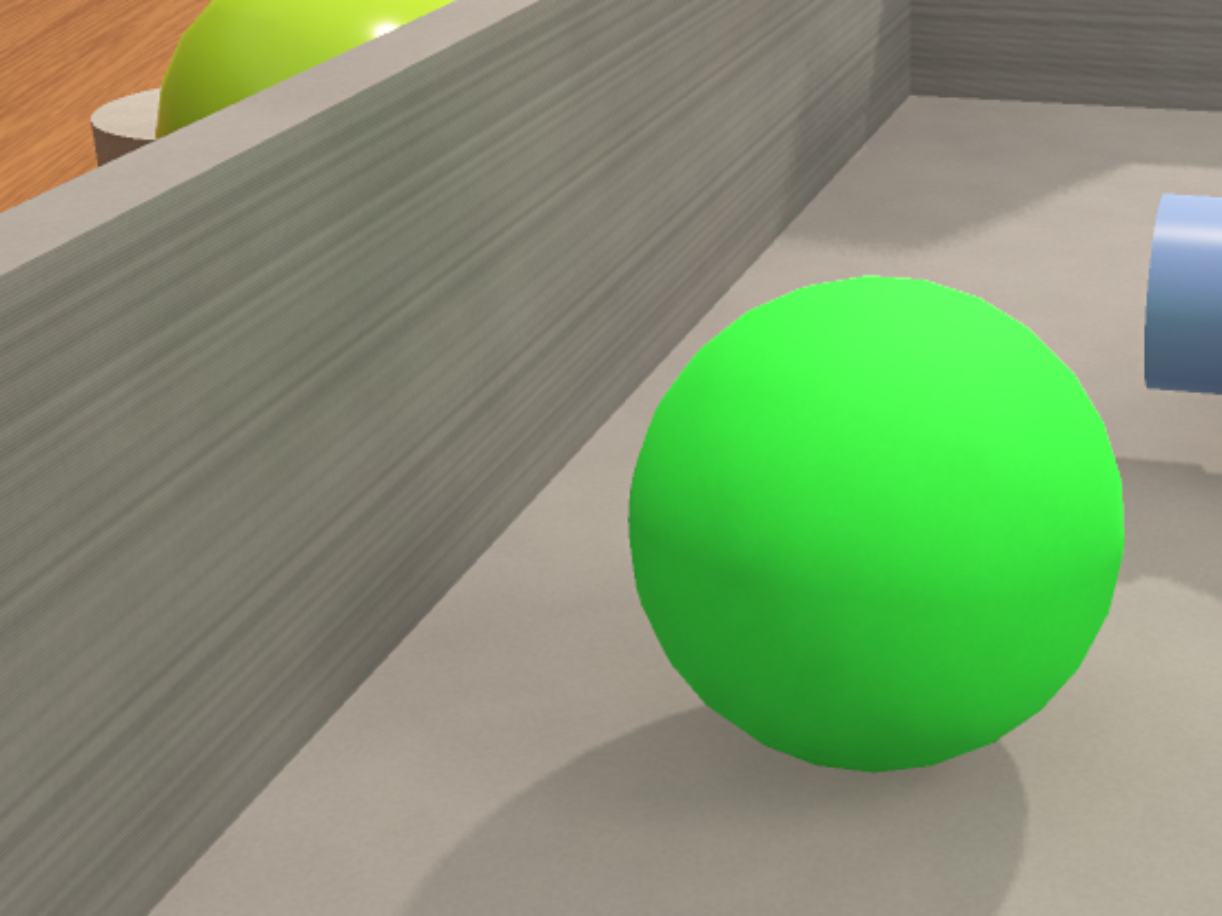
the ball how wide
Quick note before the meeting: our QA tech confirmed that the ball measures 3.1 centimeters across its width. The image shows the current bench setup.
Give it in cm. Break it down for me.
True size = 3.1 cm, as given
So the width is 3.1 cm.
